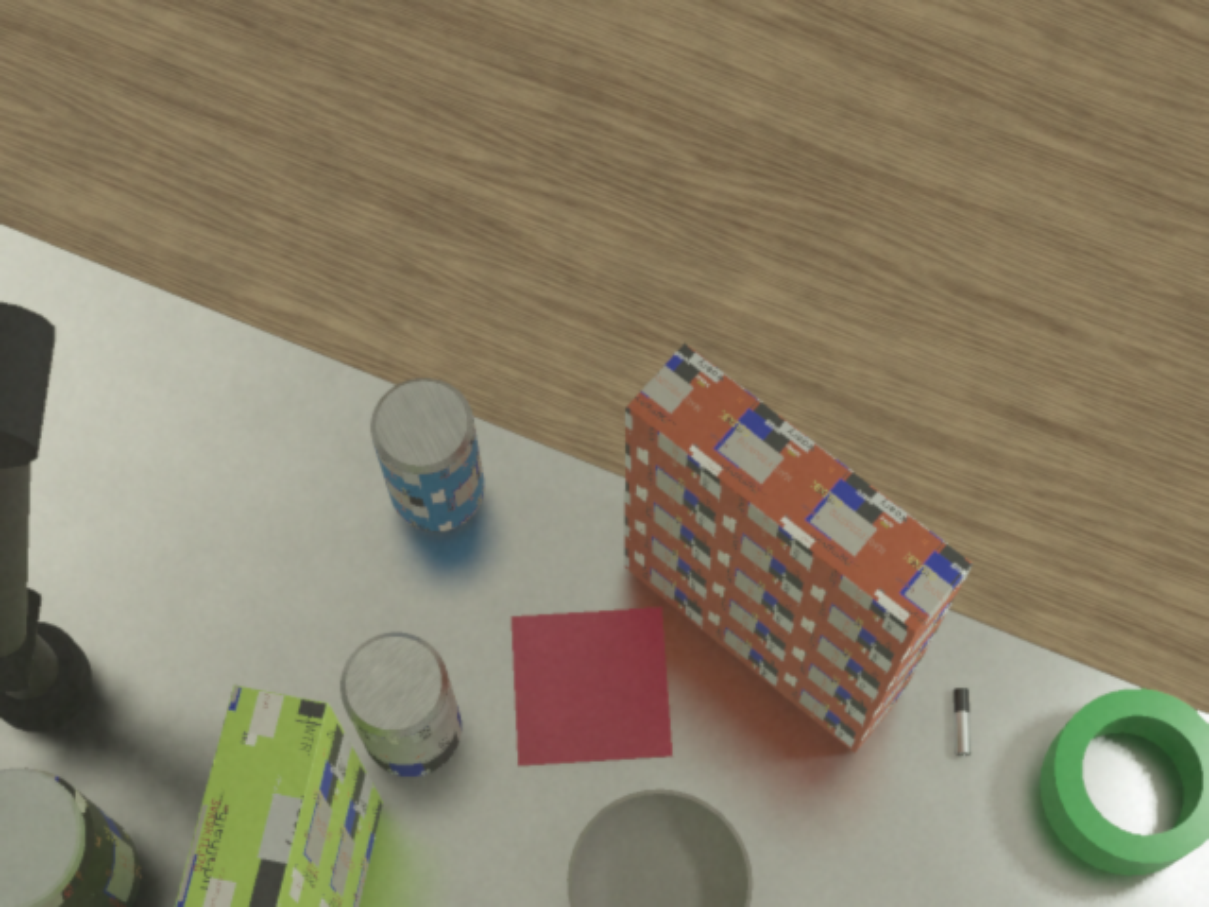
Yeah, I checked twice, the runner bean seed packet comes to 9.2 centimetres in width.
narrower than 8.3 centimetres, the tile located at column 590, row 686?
No.

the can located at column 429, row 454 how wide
About 6.2 centimetres.

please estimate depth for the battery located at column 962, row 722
About 133.1 centimetres.

